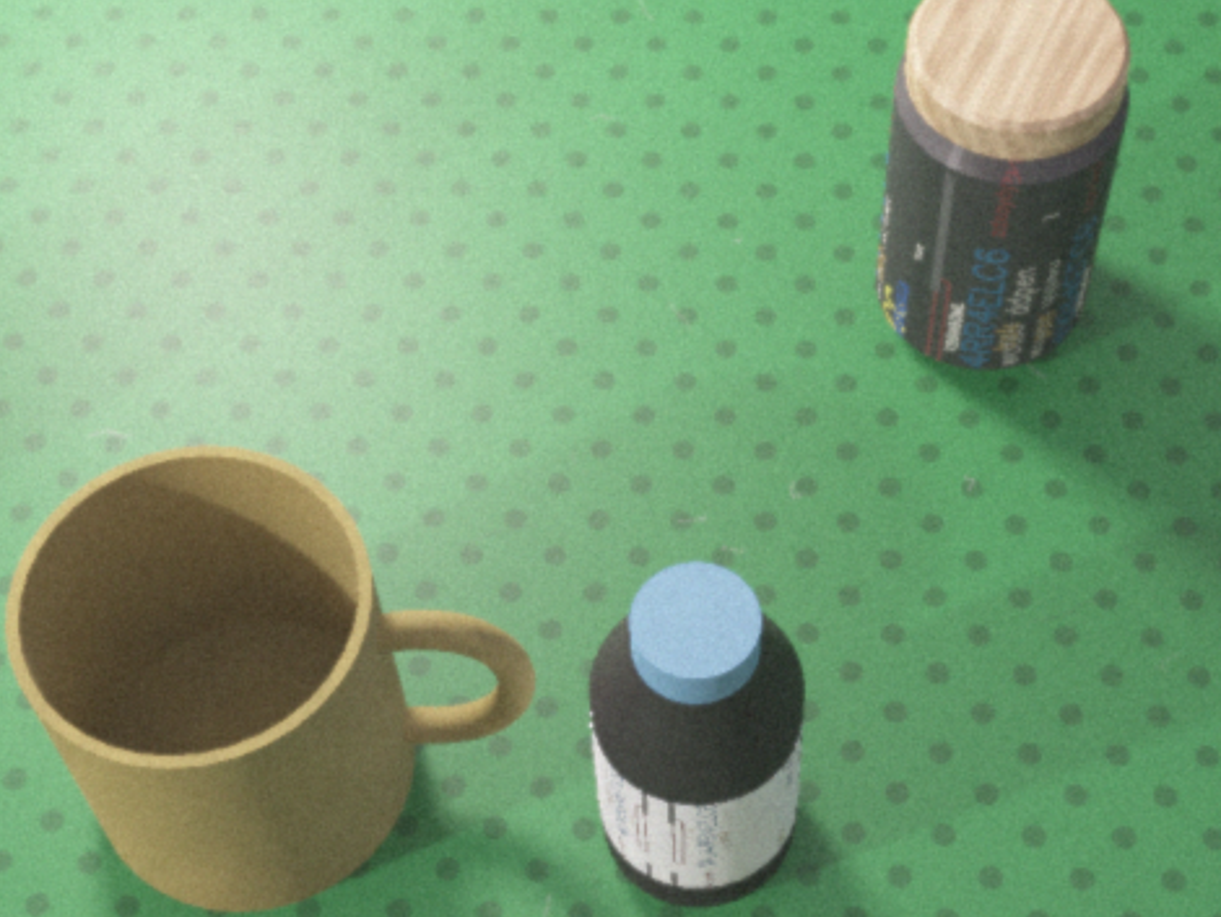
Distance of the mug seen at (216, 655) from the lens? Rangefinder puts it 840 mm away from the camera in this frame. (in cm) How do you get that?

Depth ≈ 84.0 cm (as stated)
Answer: 84.0 cm
